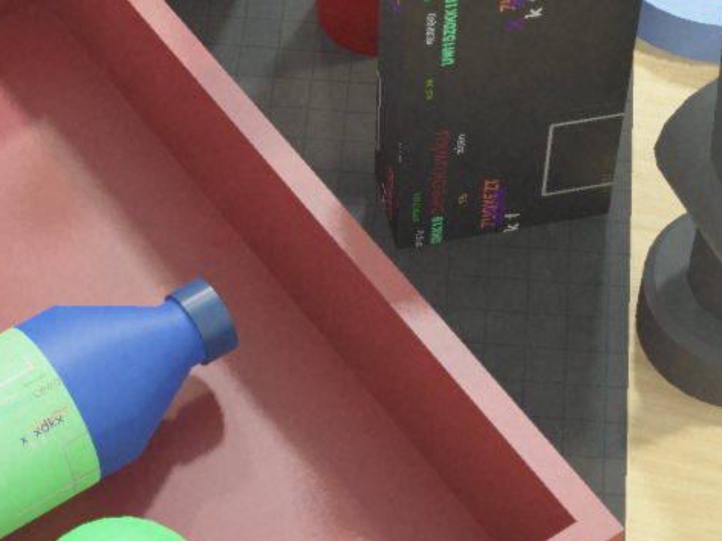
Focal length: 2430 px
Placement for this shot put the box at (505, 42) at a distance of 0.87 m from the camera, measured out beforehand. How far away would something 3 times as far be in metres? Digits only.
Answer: 2.61
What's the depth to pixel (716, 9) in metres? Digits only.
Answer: 1.01
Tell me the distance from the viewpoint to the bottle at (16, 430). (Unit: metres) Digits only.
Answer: 0.84
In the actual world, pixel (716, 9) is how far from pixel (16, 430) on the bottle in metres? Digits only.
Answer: 0.35
